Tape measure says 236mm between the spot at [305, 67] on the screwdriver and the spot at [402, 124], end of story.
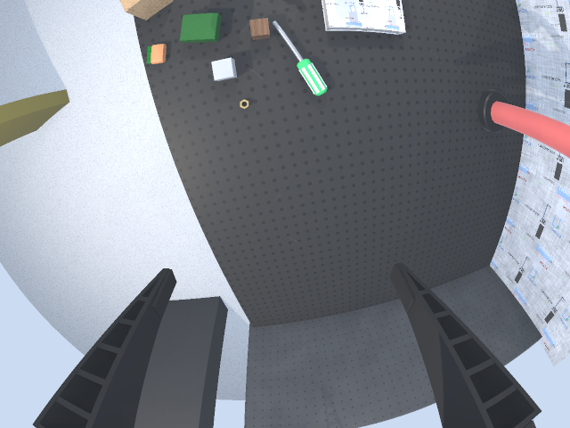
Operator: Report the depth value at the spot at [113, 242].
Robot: 1790mm
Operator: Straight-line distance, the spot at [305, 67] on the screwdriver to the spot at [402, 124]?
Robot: 236mm
